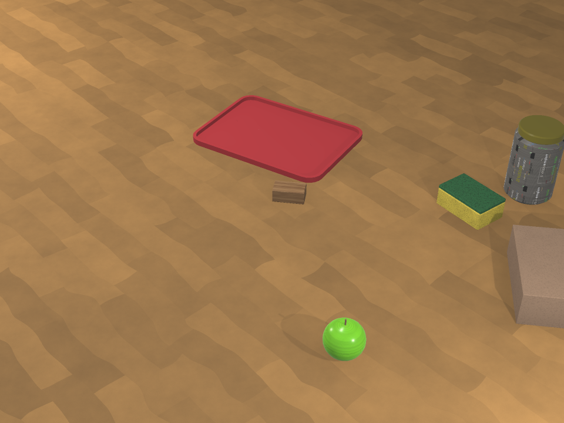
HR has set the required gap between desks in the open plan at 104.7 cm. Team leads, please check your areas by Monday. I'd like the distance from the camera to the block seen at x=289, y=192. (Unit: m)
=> Approx. 1.44 metres.
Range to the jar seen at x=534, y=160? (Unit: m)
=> Approx. 1.4 metres.
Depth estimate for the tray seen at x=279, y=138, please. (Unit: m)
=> Approx. 1.63 metres.
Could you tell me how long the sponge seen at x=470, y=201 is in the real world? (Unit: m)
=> Approx. 0.11 metres.
